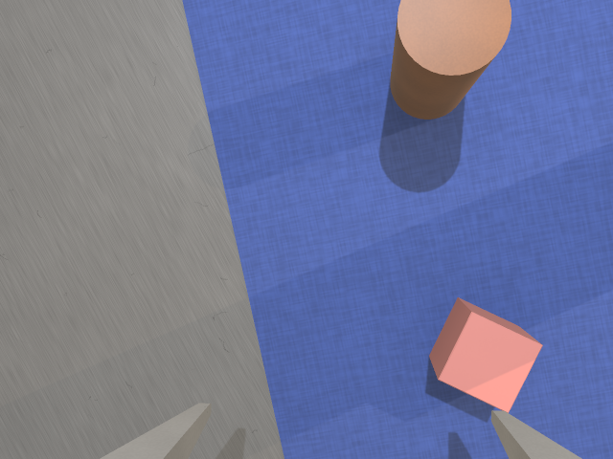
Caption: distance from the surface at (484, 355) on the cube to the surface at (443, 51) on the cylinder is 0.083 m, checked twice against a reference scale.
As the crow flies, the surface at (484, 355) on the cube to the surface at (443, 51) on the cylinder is 0.083 m.
